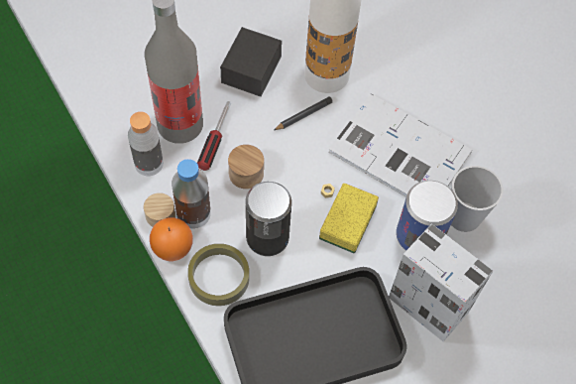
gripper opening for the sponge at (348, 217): 0.06 meters
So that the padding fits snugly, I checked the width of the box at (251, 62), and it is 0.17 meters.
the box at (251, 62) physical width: 0.17 meters
